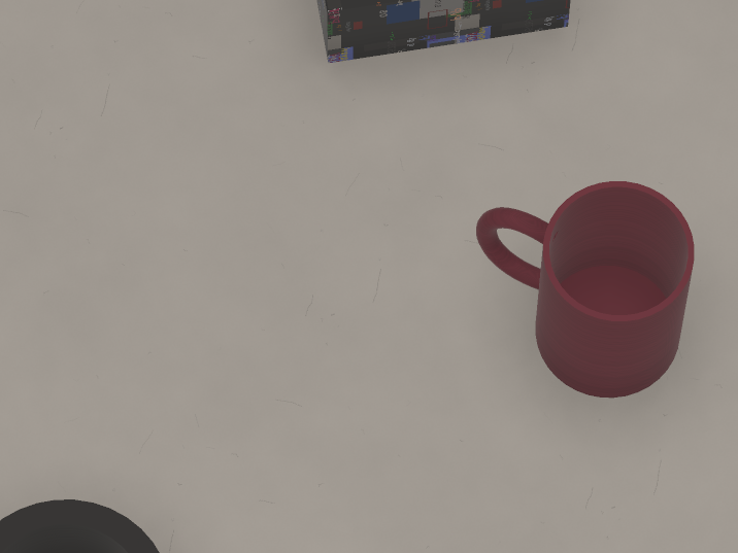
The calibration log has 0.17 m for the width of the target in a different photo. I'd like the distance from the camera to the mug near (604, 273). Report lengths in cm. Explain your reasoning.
Real size ≈ 8.7 cm
Opposite edges: (536, 316), (690, 231)
Size in pixels = √((690 - 536)² + (316 - 231)²) = 176 px
Focal length ≈ 4490 px
Depth = focal length · real size / size in pixels = 4490 · 8.7 / 176 = 221.9 cm
